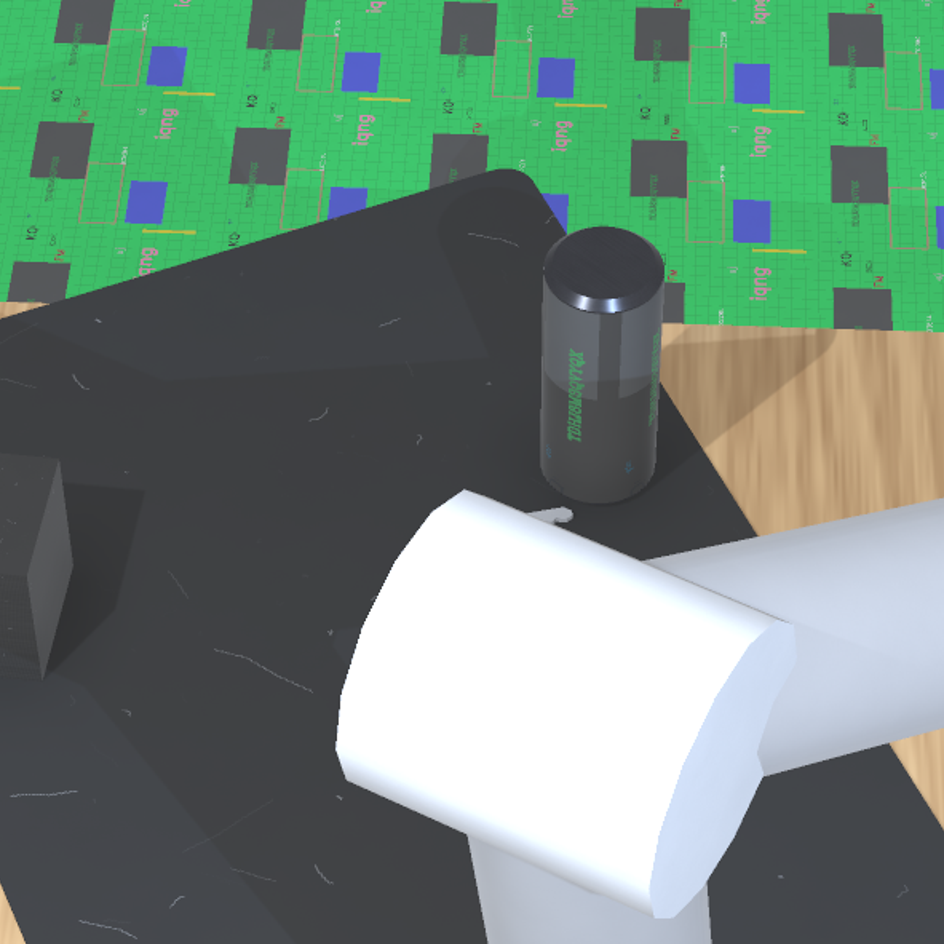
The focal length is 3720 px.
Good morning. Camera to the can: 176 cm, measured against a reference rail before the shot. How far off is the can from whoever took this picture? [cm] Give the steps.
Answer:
Depth = 176.0 cm, as given
So the depth is 176.0 cm.
